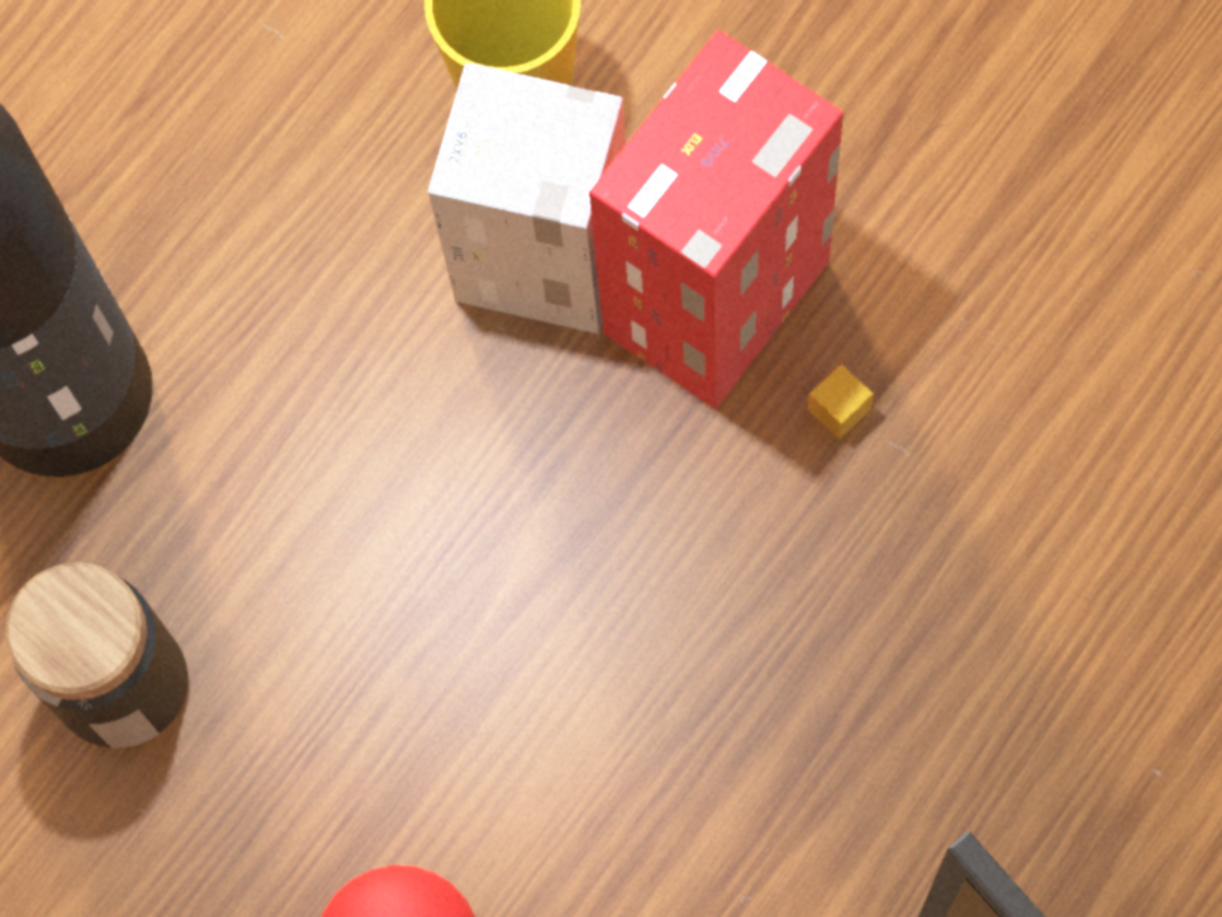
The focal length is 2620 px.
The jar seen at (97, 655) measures 6.4 cm across.
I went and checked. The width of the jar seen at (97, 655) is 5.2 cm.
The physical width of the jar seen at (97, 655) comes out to 5.2 cm.
